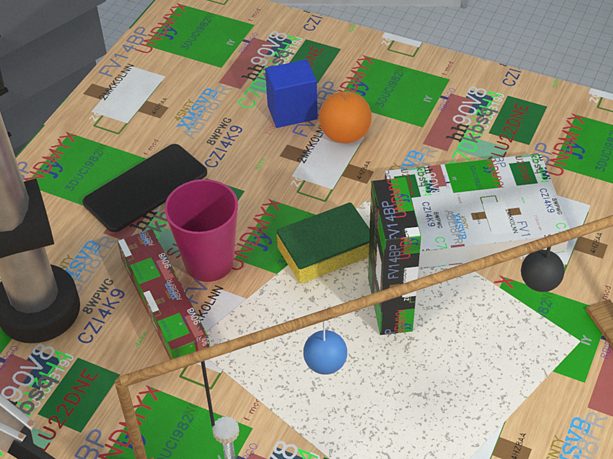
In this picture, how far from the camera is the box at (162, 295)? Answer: That's 1254 mm.
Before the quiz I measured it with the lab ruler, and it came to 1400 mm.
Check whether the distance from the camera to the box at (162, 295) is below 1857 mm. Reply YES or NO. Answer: YES
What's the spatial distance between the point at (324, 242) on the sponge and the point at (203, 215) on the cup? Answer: Straight line: 168 mm.
